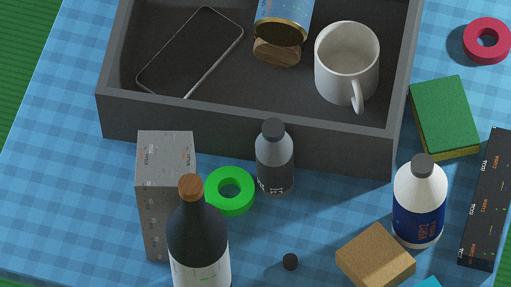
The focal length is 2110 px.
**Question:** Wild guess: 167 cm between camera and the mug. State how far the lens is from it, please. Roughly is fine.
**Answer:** 294 cm

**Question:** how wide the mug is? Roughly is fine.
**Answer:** 9 cm

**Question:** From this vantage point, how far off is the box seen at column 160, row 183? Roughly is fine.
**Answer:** 262 cm

